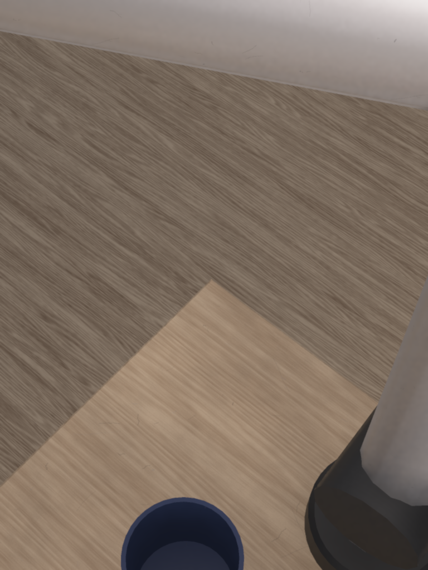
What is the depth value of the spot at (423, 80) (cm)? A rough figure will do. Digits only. 26
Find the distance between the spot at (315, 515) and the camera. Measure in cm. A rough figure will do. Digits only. 63
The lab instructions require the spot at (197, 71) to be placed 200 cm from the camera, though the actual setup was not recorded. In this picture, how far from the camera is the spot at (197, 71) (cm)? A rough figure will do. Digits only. 212
